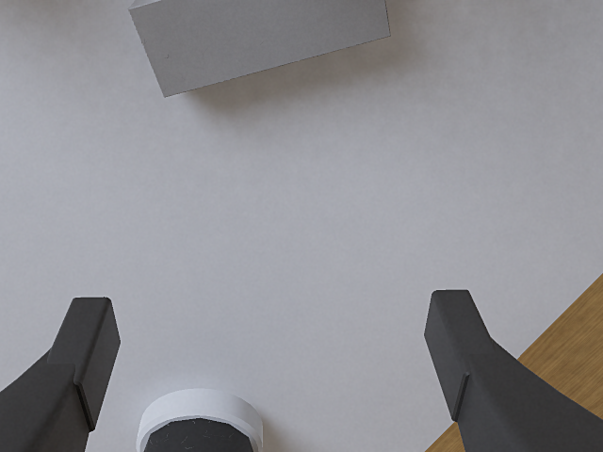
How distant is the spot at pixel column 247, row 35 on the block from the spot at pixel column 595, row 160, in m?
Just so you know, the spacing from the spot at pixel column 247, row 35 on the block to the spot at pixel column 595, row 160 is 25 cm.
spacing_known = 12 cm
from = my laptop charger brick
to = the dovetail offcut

0.25 meters

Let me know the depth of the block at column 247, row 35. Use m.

The depth is 0.294 meters.

